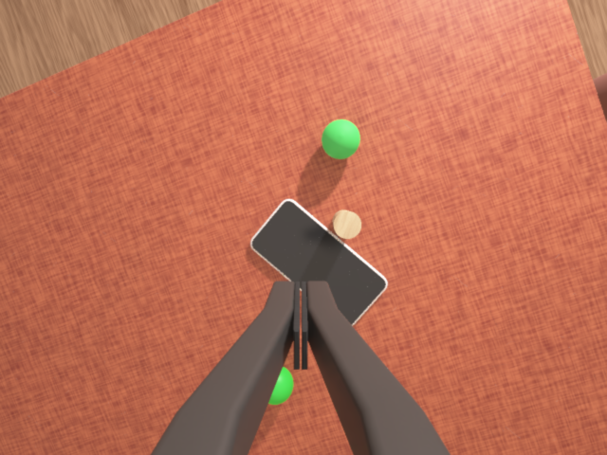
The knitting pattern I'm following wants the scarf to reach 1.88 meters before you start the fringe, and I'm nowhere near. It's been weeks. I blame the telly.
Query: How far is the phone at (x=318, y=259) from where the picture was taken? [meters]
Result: 0.364m.
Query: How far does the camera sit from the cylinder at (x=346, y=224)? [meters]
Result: 0.285m.
